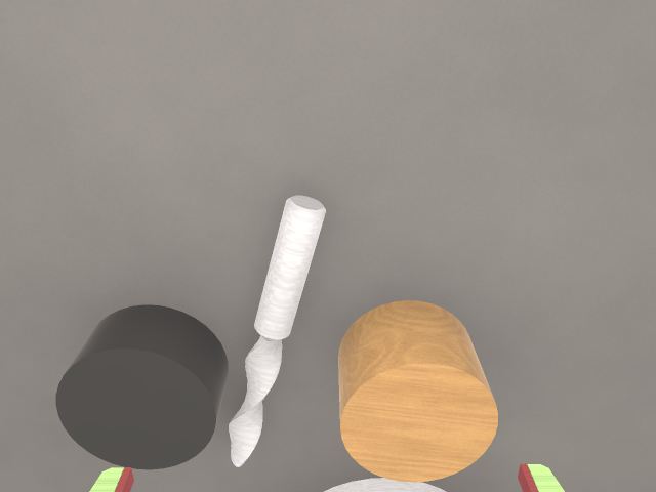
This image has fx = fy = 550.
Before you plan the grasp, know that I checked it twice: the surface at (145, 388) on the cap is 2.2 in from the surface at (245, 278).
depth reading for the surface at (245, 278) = 8.7 in.
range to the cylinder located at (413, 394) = 7.7 in.
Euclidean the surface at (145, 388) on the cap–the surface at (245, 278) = 2.2 in.
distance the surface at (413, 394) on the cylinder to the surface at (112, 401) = 4.5 in.
